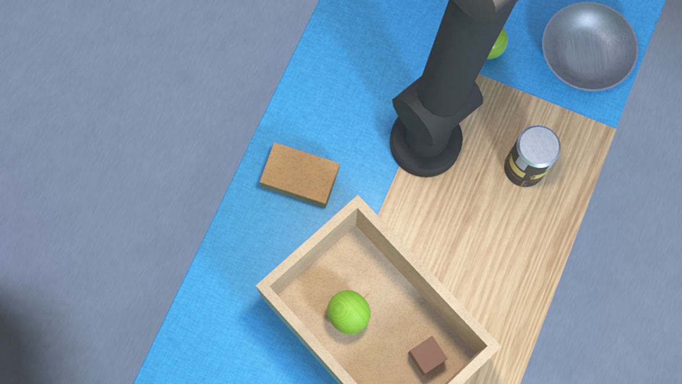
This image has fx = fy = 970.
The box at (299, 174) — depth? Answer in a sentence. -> The box at (299, 174) has a depth from the camera of 1.53 m.
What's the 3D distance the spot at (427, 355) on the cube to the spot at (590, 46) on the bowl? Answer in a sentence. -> The segment joining the spot at (427, 355) on the cube and the spot at (590, 46) on the bowl has a length of 0.59 m.
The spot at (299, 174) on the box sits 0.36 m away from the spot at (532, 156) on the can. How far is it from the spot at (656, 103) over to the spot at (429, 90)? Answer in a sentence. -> As the crow flies, the spot at (656, 103) to the spot at (429, 90) is 1.39 m.
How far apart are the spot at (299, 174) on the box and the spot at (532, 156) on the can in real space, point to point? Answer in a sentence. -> Measured point to point, the spot at (299, 174) on the box and the spot at (532, 156) on the can are 0.36 m apart.
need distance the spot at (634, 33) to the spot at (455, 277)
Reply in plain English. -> Straight-line distance, the spot at (634, 33) to the spot at (455, 277): 0.5 m.
